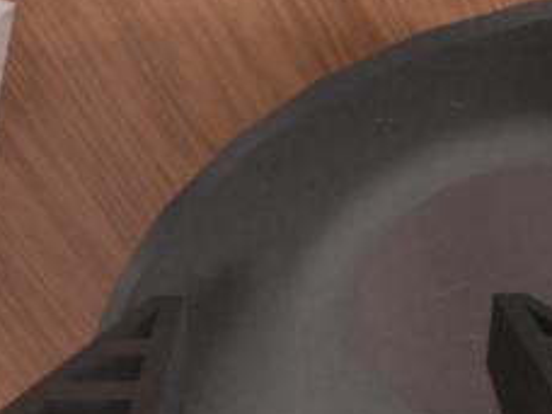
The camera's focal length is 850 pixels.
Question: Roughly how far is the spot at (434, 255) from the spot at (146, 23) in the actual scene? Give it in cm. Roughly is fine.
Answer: 8 centimetres

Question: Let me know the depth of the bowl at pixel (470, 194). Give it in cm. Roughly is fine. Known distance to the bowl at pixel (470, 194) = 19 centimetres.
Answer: 19 centimetres

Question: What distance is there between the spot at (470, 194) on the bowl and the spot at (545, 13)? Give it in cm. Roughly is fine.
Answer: 8 centimetres

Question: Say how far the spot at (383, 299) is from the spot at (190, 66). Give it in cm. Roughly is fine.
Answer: 7 centimetres

